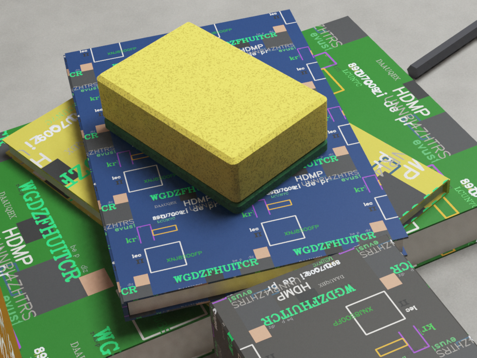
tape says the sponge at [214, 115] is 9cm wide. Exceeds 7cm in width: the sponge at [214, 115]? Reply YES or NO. YES
